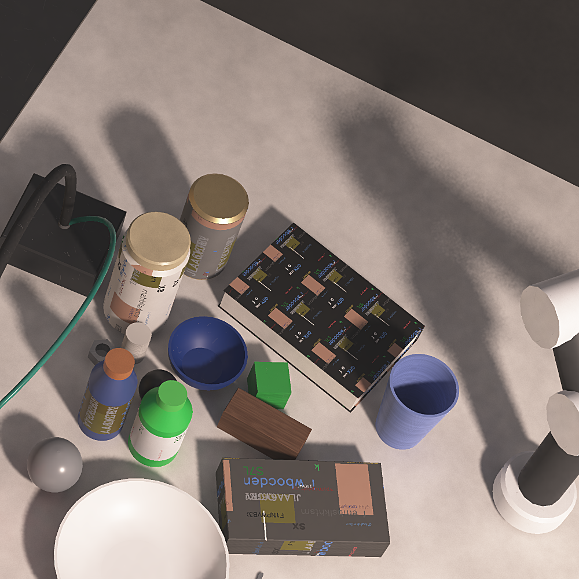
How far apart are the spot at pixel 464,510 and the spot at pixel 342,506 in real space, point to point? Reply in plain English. I'd say 0.15 m.
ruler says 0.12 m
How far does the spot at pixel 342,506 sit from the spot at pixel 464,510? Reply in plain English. According to the information above, 0.12 m.
